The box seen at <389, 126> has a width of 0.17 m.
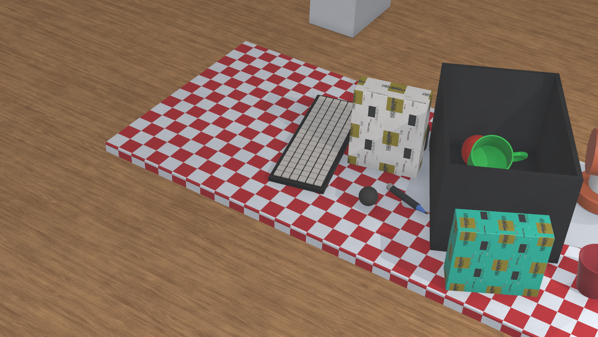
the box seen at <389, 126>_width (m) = 0.17
